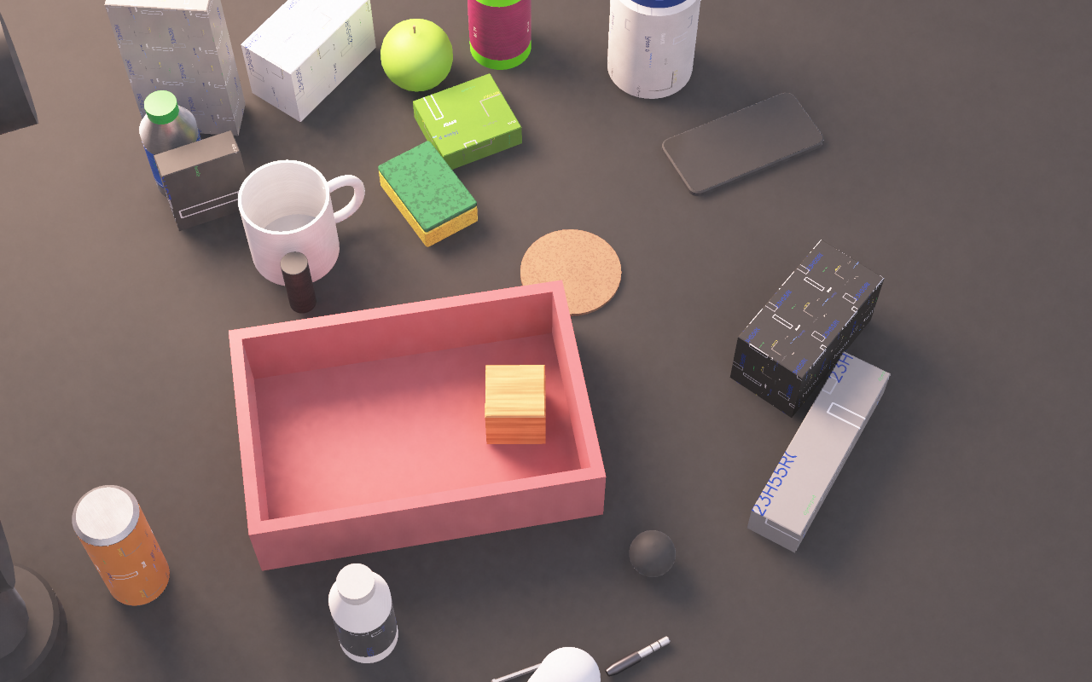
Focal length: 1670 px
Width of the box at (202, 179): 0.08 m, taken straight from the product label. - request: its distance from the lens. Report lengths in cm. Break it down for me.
Physical size = 8.0 cm, as given
Edge pixels: (165, 193), (243, 167)
Apparent size = √((243 − 165)² + (193 − 167)²) = 82 px
Distance from the camera = focal length × physical size / apparent size = 1670 × 8.0 / 82 = 162.9 cm
